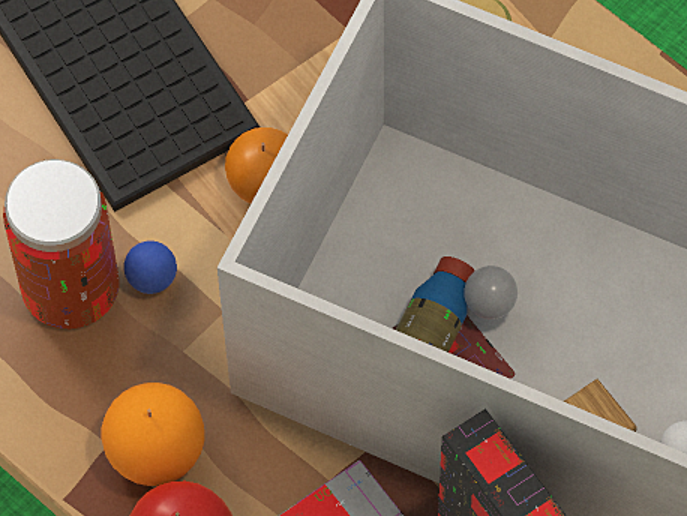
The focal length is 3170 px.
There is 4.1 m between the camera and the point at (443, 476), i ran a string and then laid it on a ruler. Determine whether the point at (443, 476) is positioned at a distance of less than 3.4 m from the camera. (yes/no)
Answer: No.
